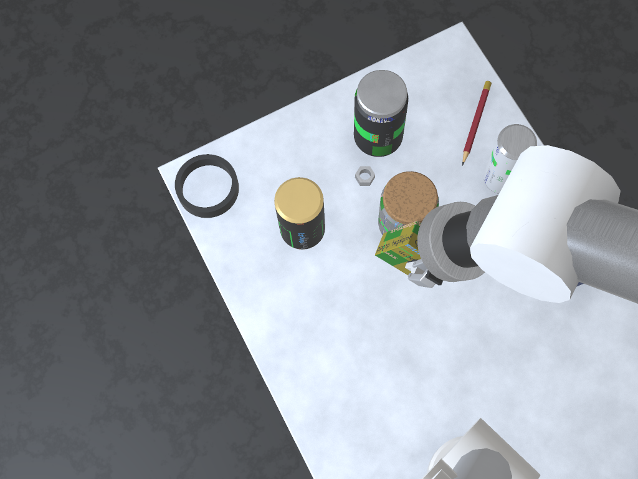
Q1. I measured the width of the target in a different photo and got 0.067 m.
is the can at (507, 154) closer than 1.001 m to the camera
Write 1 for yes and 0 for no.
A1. 0

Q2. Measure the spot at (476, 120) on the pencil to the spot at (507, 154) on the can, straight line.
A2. 0.165 m

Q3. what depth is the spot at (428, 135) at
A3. 1.365 m

